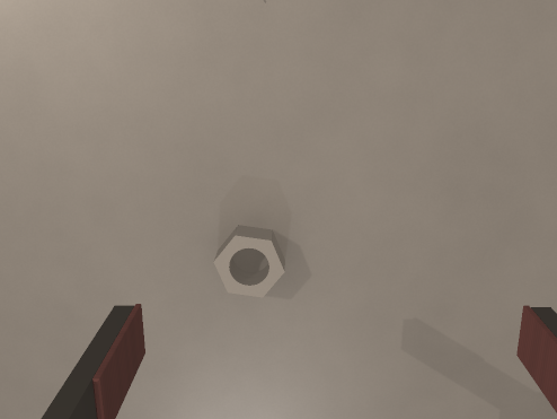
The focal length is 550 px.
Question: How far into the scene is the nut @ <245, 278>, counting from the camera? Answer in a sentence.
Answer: Seen from the camera, the nut @ <245, 278> lies at a depth of 23.7cm.

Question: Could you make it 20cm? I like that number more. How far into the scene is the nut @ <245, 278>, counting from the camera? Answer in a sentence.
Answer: The camera sees the nut @ <245, 278> at a depth of 23.7cm.

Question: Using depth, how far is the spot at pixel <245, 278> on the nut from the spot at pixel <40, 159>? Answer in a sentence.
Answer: The vector from the spot at pixel <245, 278> on the nut to the spot at pixel <40, 159> has a length of 9.9cm.

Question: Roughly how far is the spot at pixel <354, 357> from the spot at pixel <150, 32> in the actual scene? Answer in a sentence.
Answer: Going straight from the spot at pixel <354, 357> to the spot at pixel <150, 32> covers 16.6cm.

